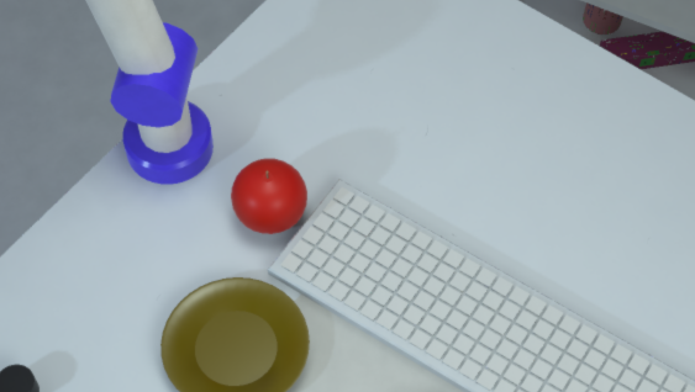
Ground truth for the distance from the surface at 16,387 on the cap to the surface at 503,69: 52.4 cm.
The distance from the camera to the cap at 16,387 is 96.8 cm.
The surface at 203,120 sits 109.2 cm from the camera.
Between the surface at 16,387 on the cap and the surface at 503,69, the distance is 52.4 cm.
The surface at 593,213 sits 108 cm from the camera.
